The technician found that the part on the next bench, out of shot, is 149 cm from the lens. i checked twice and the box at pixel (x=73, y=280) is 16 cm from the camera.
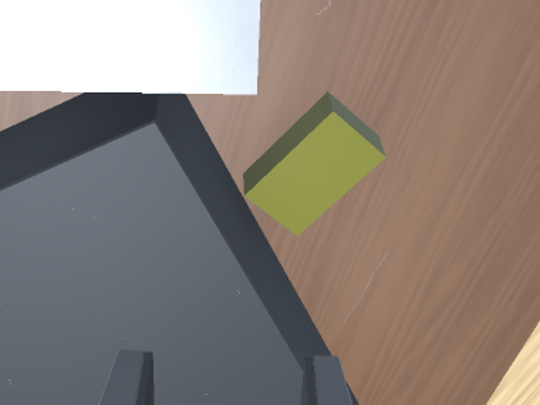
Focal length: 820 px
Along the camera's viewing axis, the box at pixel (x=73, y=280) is 16 cm out.
